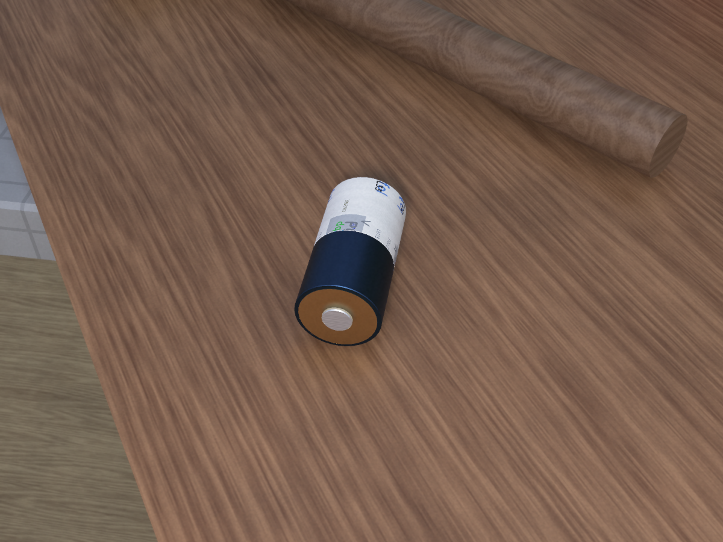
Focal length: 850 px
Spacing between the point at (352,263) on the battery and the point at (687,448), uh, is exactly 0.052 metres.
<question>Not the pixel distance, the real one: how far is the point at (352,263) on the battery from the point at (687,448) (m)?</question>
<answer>0.052 metres</answer>
